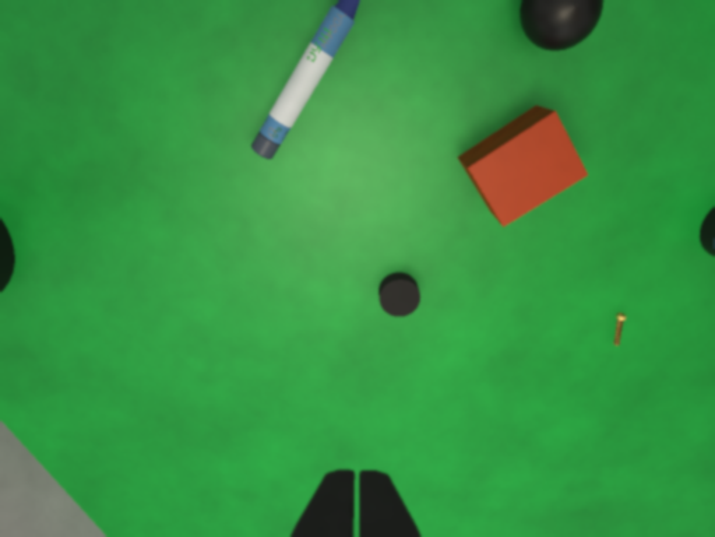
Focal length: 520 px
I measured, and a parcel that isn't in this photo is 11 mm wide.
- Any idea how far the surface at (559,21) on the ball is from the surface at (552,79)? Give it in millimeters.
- 49 mm
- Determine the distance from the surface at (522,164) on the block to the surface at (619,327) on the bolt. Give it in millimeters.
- 149 mm
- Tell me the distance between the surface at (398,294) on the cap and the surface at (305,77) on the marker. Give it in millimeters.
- 142 mm
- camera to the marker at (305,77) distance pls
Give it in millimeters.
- 281 mm
